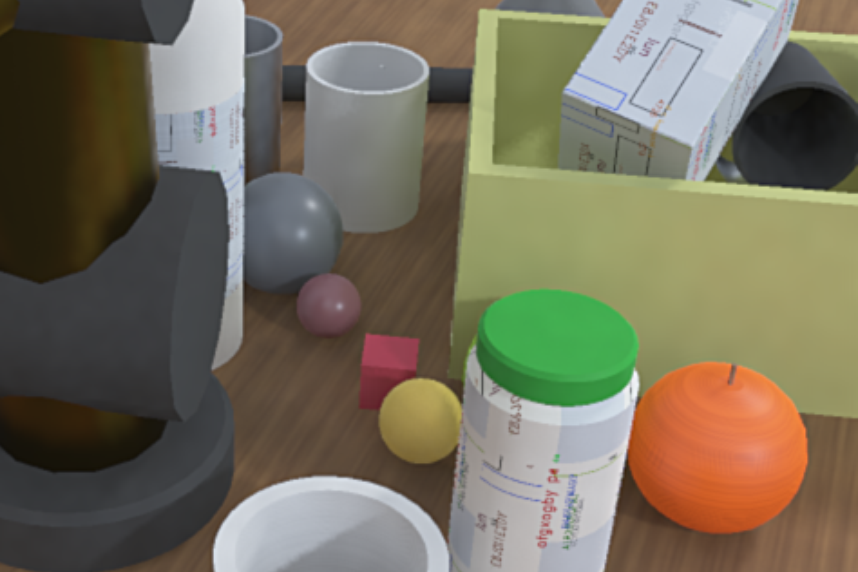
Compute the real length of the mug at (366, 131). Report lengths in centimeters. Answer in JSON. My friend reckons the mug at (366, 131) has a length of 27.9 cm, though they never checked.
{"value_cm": 11.5}
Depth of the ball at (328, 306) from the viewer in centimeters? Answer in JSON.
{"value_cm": 75.9}
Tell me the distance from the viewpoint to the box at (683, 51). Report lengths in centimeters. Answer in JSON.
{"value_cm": 68.9}
